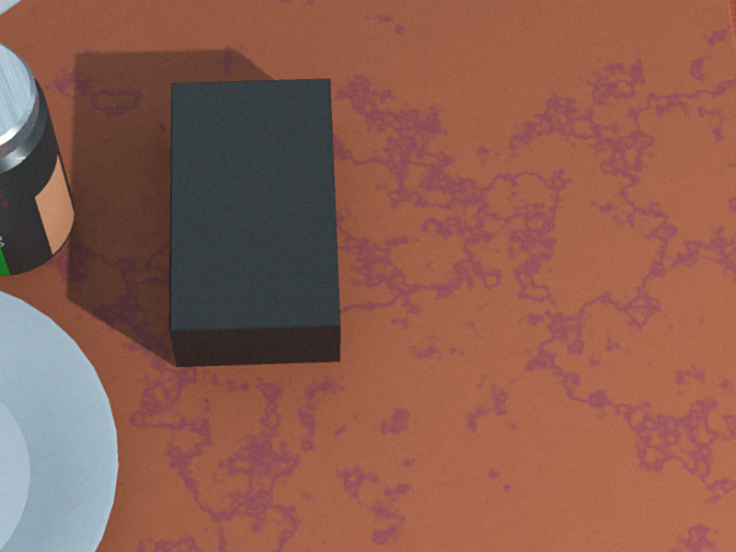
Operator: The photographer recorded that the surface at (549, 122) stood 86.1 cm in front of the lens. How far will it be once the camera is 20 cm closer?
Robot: 66.1 cm
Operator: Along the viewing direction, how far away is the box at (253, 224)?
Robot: 78.6 cm
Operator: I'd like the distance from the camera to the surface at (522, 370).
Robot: 80 cm
